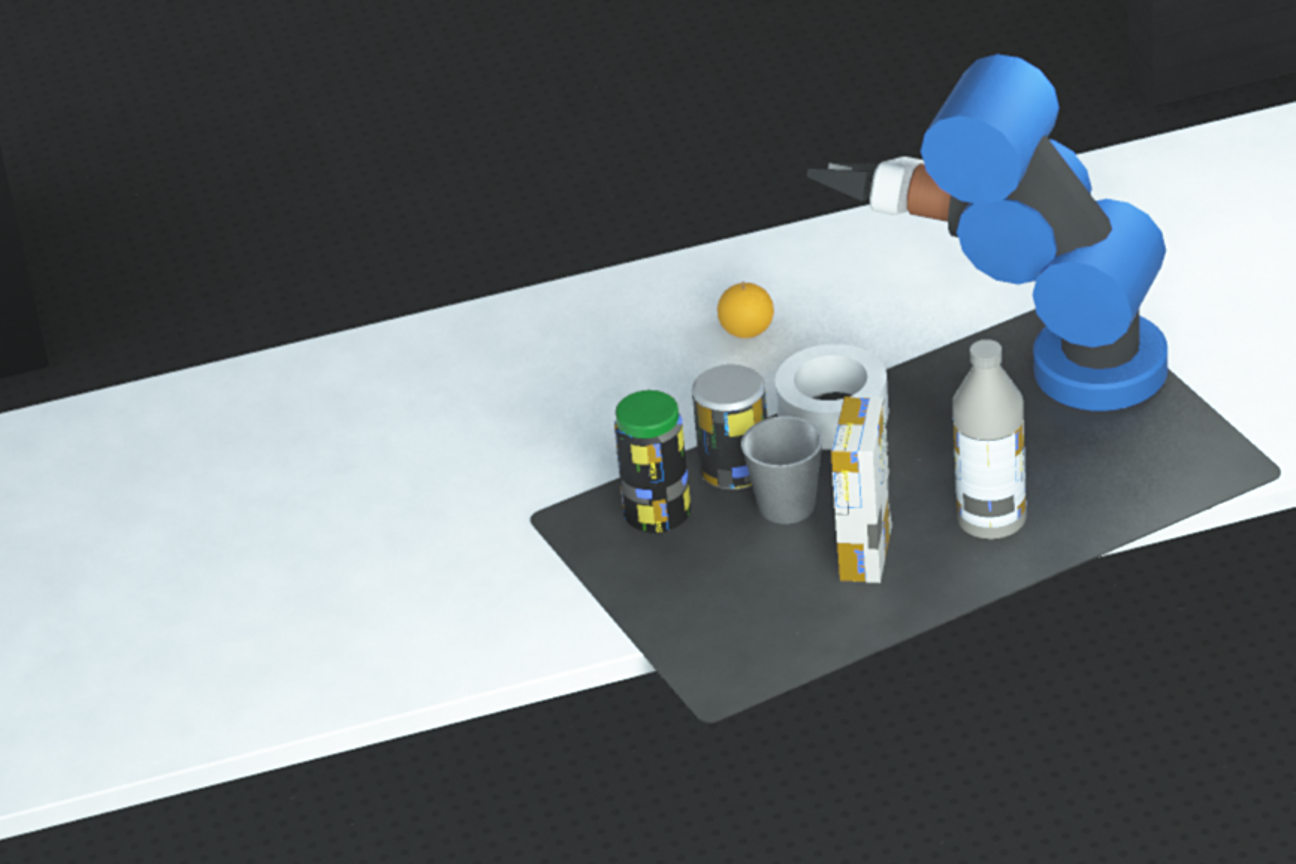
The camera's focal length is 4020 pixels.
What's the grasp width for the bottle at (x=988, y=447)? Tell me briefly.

Somewhere near 0.07m.

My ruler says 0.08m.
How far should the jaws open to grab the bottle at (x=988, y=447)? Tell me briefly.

0.08m, as you mentioned.

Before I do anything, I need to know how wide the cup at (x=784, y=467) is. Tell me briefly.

0.08m wide.

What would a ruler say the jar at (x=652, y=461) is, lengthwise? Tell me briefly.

0.18m.

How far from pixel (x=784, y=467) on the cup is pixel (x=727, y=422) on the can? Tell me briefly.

I get 0.1m.

